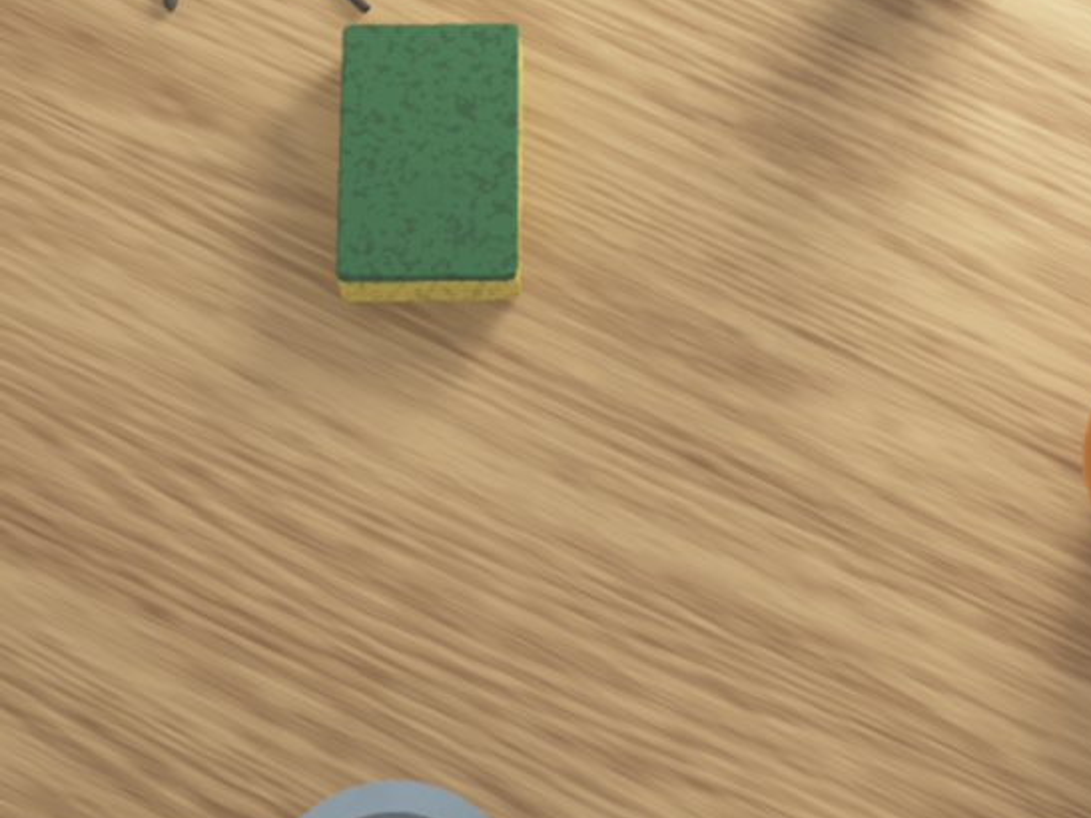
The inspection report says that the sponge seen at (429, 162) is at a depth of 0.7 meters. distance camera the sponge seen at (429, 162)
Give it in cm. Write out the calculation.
Distance ≈ 70.0 cm, as given
There's nothing to calculate: the depth is 70.0 cm.
